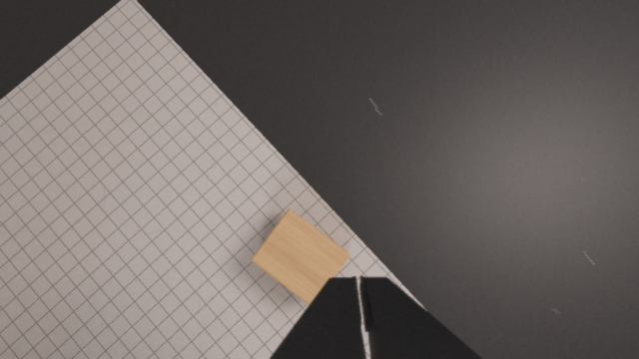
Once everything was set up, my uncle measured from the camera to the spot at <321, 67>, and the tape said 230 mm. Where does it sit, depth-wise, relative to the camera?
230 mm
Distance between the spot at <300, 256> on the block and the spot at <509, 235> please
roughly 111 mm
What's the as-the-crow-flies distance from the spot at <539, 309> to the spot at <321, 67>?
roughly 171 mm
